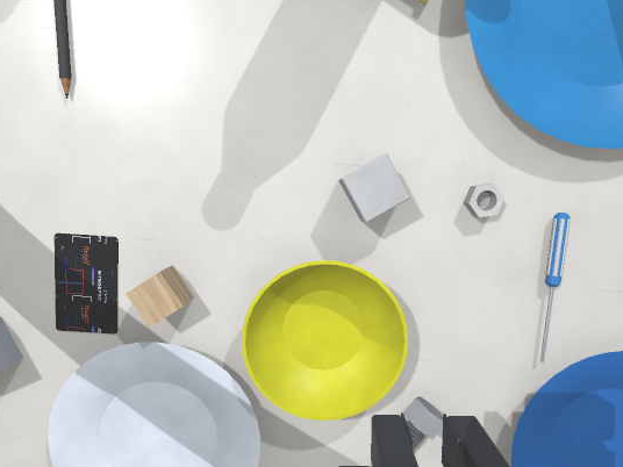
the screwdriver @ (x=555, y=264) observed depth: 36.1 cm.
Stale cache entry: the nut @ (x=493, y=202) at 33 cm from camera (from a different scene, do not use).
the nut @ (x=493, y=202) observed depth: 36.1 cm.
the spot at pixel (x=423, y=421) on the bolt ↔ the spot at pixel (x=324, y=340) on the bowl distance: 10.5 cm.
